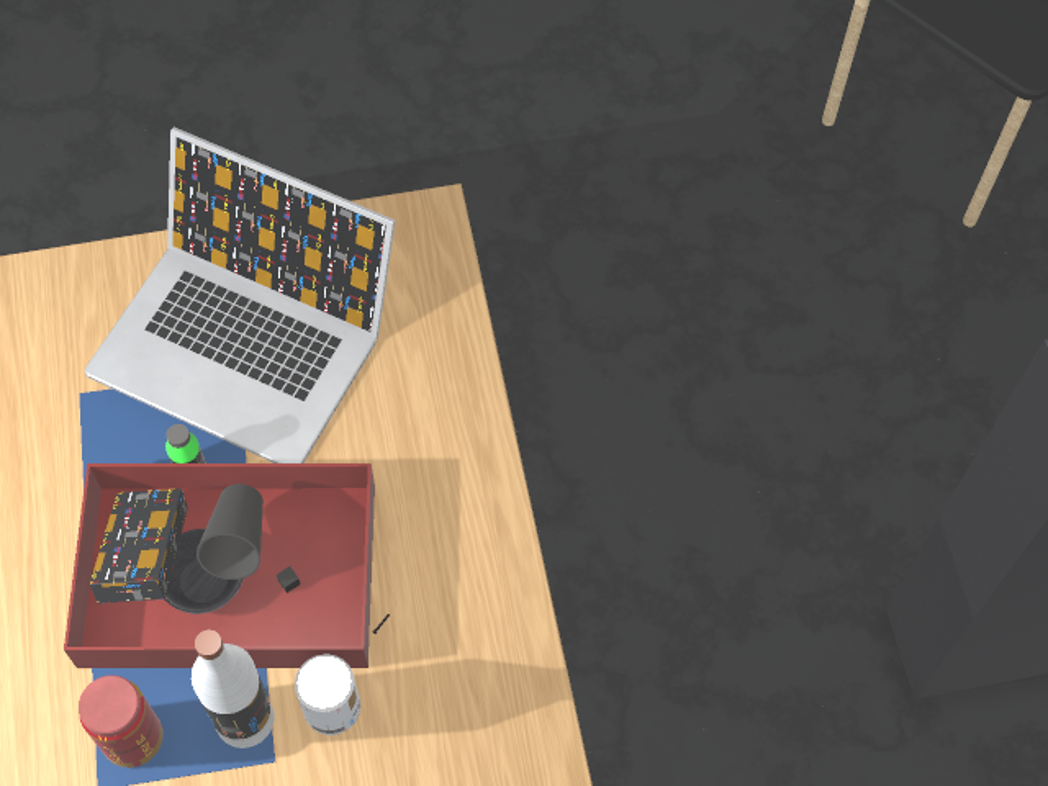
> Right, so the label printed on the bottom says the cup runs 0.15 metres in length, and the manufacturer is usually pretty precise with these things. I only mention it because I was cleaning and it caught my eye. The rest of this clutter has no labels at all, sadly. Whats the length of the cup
0.15 metres
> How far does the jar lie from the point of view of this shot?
about 2.43 metres
